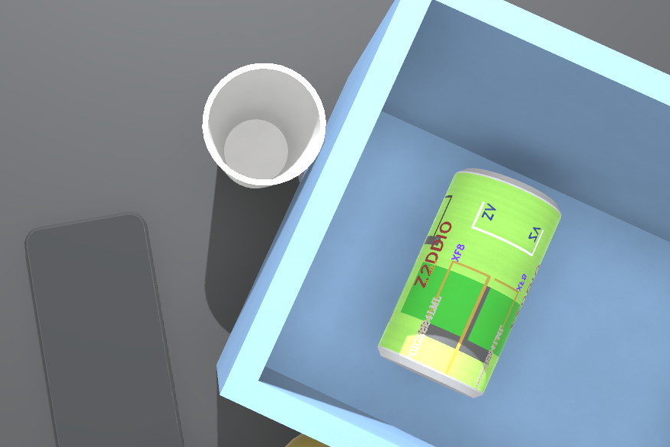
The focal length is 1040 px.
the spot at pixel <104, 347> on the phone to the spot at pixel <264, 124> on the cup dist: 17 cm
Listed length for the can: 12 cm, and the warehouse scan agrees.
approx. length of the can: 12 cm
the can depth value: 57 cm
